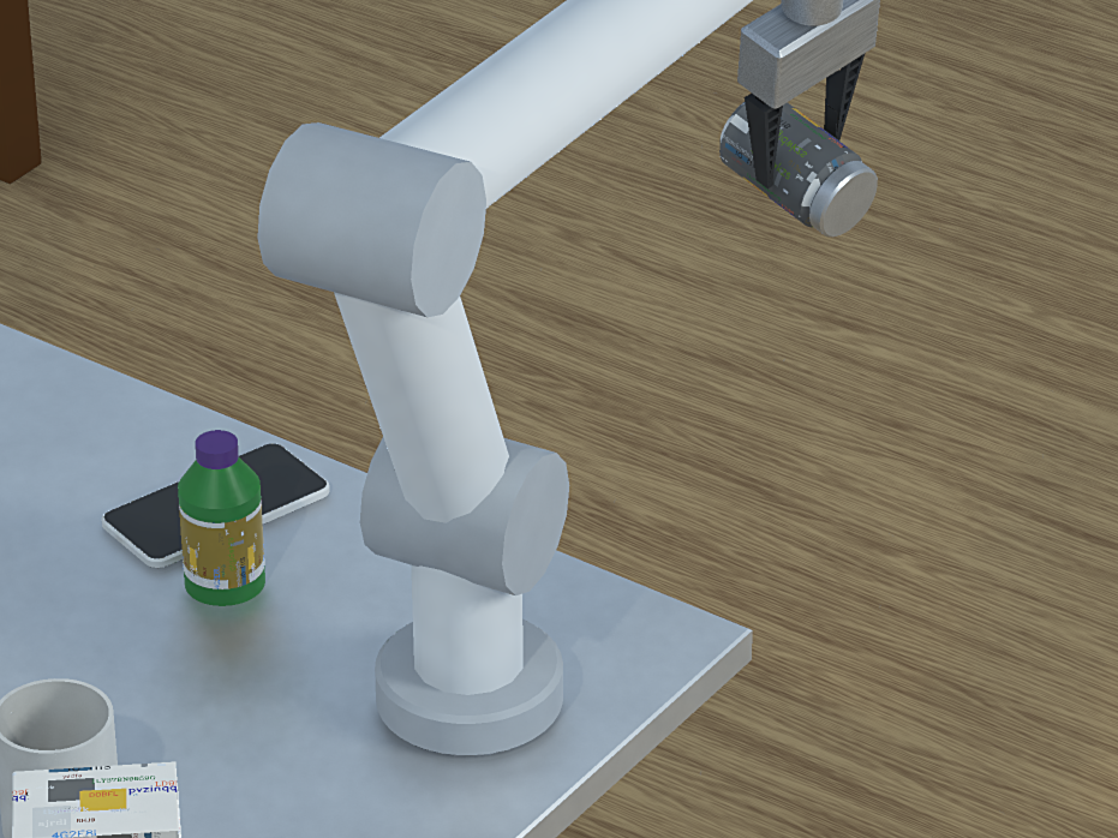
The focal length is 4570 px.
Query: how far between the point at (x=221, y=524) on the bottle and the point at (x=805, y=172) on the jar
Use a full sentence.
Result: From the point at (x=221, y=524) on the bottle to the point at (x=805, y=172) on the jar it is 0.54m.
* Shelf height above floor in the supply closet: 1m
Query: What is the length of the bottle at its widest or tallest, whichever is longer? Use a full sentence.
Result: The overall length of the bottle works out to 0.13m.
